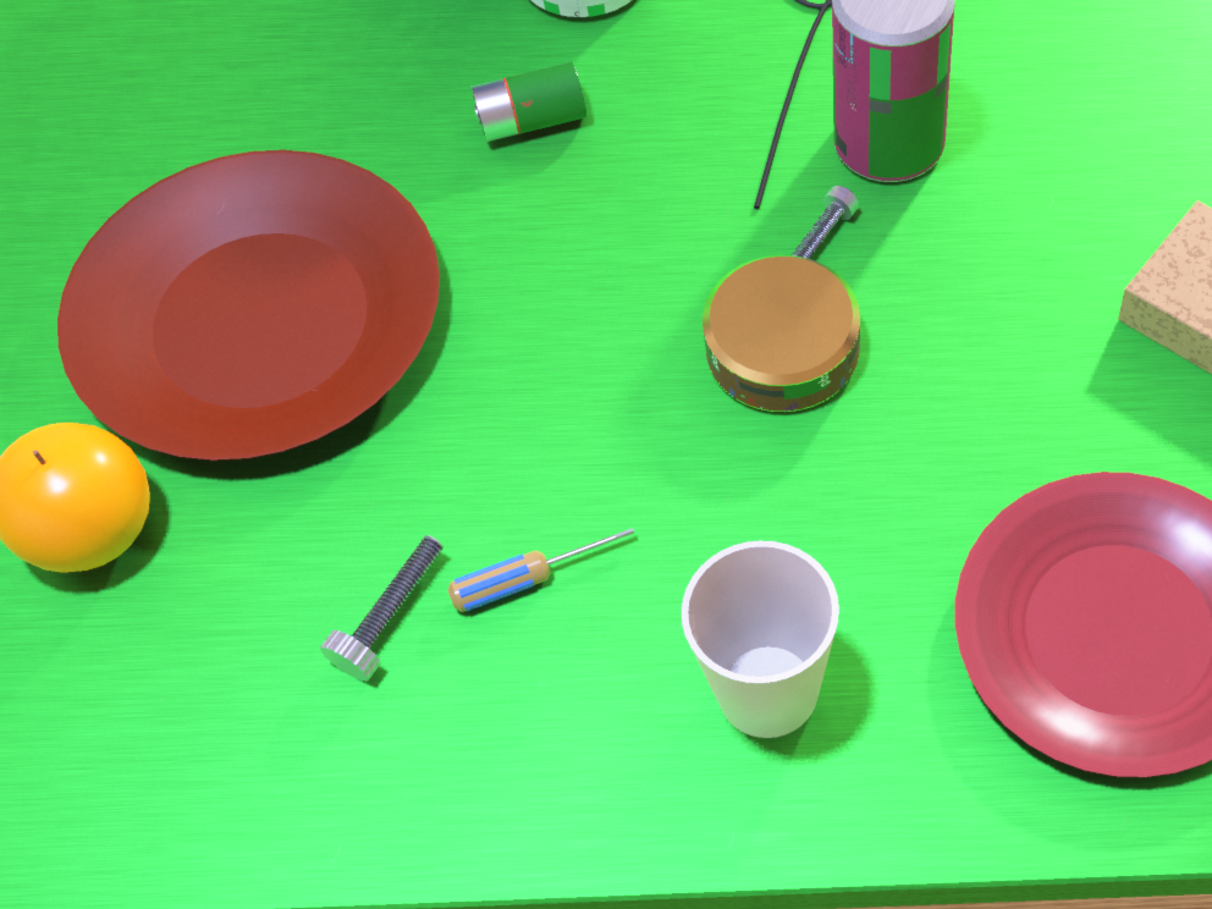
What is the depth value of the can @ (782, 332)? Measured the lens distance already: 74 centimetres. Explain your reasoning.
Distance from the camera: about 74.0 cm (given)
There's nothing to calculate: the depth is 74.0 cm.
